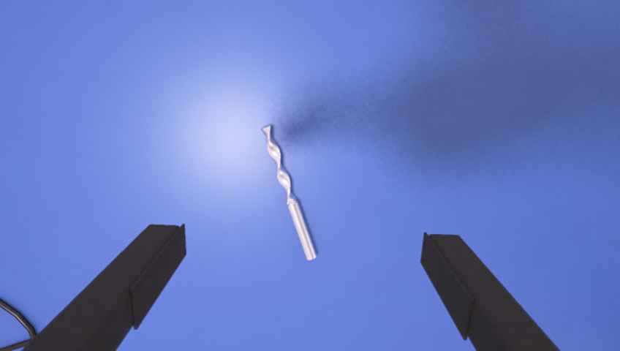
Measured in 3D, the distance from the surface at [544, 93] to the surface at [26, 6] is 32.2 centimeters.
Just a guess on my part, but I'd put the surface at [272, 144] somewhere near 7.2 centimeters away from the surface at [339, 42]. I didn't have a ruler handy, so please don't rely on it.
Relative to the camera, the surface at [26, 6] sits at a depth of 23.5 centimeters.
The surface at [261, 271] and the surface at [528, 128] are 20.2 centimeters apart.
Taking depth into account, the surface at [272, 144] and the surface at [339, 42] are 7.5 centimeters apart.
